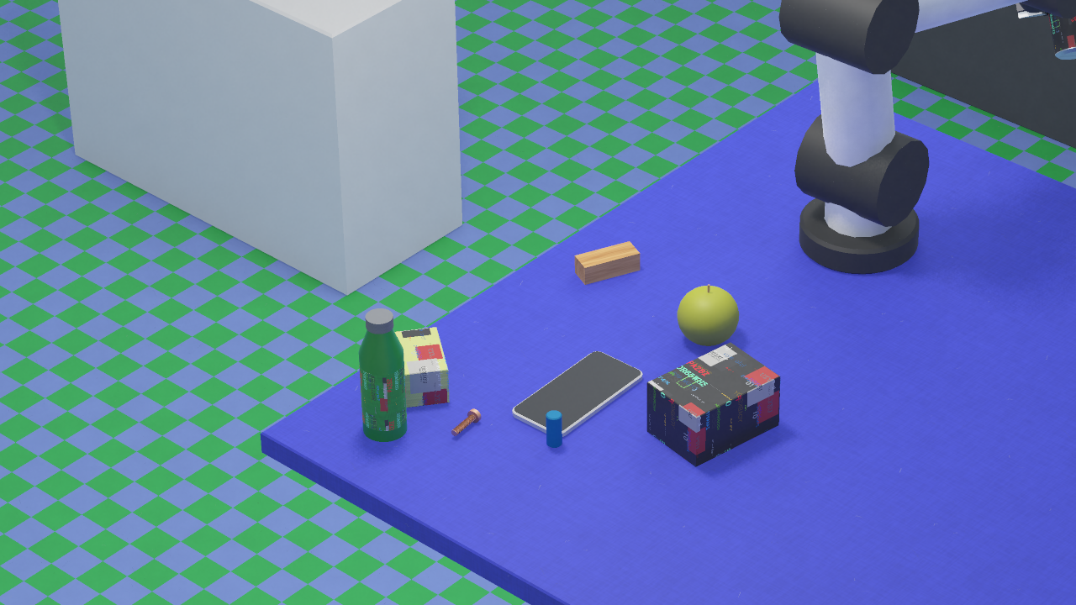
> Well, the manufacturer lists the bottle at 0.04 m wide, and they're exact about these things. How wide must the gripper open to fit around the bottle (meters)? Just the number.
0.04
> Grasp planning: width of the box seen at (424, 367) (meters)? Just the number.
0.04
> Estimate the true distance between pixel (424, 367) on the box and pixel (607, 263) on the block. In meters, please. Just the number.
0.26
